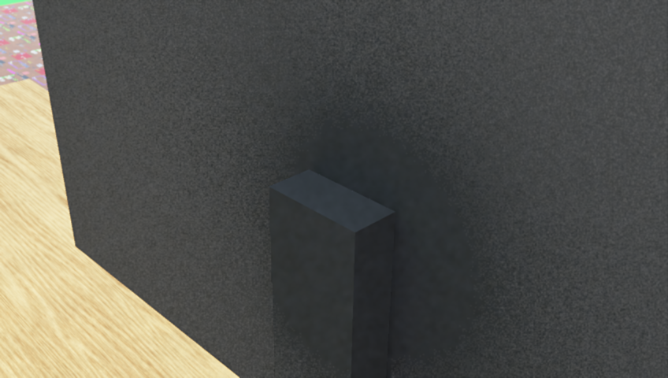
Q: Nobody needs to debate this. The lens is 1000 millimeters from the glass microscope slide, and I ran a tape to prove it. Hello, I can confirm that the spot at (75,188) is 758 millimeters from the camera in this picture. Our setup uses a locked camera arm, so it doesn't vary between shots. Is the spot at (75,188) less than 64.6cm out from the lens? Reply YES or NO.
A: NO
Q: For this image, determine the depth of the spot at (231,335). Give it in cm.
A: Roughly 62.5cm
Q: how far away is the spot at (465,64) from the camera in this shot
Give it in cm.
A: Roughly 36.6cm
